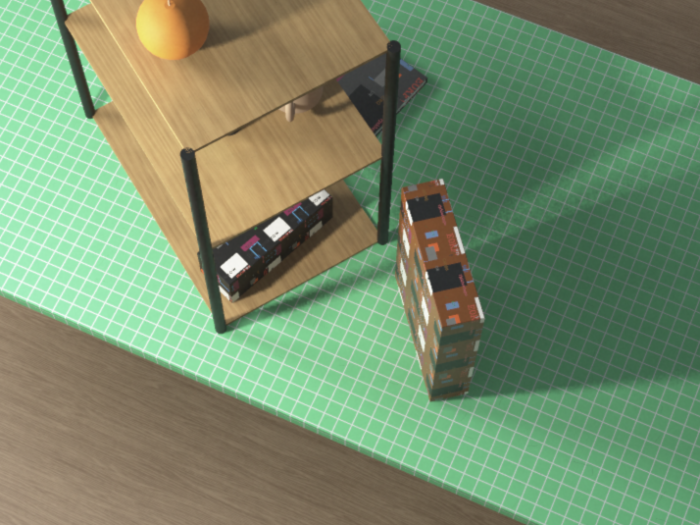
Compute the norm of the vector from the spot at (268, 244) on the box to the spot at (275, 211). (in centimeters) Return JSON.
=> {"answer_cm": 21}
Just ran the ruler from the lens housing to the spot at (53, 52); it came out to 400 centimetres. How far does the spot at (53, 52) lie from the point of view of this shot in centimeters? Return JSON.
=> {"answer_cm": 400}
